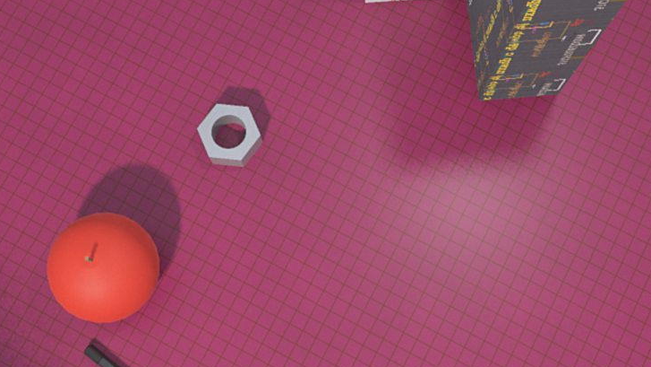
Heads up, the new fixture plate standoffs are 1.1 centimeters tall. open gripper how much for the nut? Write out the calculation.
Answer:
Distance from the camera: about 65.8 cm
Edge pixels: (205, 146), (255, 124)
Size in the image = sqrt((255 - 205)^2 + (146 - 124)^2) = 55 px
Focal length: about 950 px
True size = distance from the camera * size in the image / focal length = 65.8 * 55 / 950 = 3.8 cm
